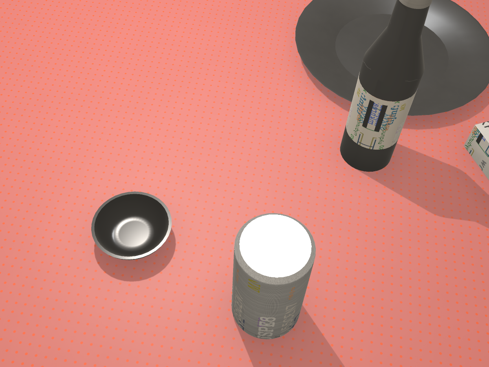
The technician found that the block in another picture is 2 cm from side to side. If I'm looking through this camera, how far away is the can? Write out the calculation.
Real span ~ 6.3 cm
Endpoints: (233, 266), (307, 285)
Span in pixels = sqrt((307 - 233)**2 + (285 - 266)**2) = 76 px
Focal length ~ 600 px
Distance from the camera = focal length * real span / span in pixels = 600 * 6.3 / 76 = 49.7 cm
